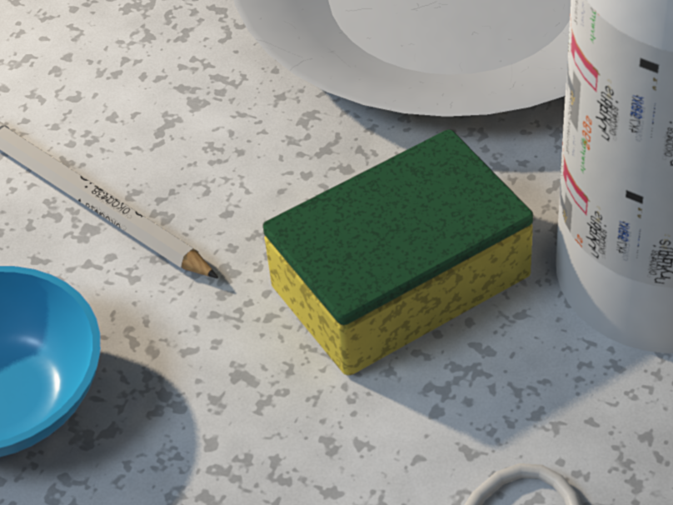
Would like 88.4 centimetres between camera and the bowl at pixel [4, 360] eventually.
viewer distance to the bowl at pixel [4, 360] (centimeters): 63.9
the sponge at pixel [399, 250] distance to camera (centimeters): 62.8
